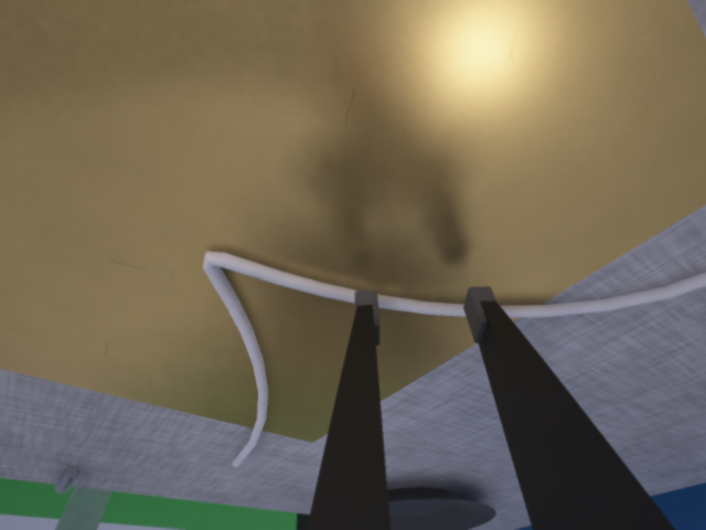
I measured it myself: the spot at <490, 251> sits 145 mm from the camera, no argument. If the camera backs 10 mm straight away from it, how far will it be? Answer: 155 mm
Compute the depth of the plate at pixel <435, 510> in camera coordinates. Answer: about 426 mm
